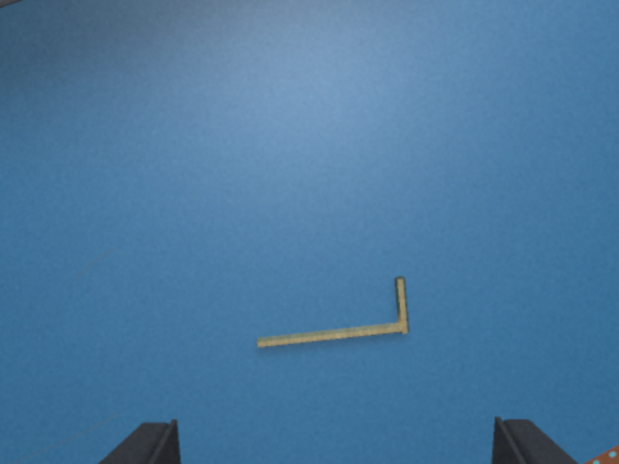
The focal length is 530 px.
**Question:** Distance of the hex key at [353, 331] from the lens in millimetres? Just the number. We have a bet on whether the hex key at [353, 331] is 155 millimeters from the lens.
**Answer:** 186

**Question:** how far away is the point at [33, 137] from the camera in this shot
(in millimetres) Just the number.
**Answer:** 179

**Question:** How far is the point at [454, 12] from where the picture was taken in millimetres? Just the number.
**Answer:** 165

